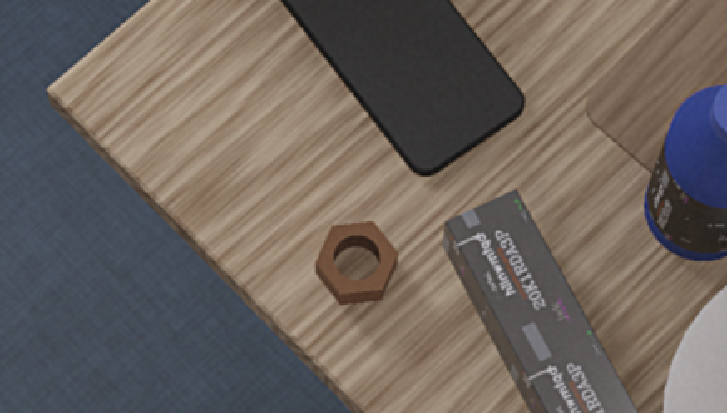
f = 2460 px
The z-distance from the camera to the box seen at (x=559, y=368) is 1.27 m.
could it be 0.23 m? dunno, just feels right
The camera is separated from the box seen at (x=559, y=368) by 1.27 m.
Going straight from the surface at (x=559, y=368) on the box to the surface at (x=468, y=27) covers 0.21 m.
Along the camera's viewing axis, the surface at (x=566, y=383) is 1.27 m out.
